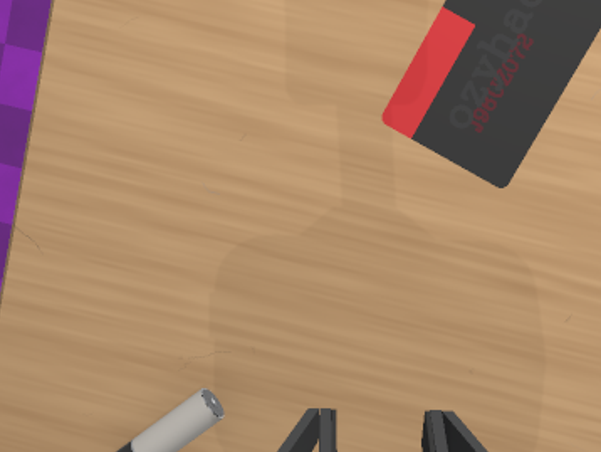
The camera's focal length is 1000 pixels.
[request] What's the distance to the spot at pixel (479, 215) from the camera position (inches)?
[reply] 14.8 in
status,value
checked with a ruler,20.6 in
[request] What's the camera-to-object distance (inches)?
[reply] 20.6 in
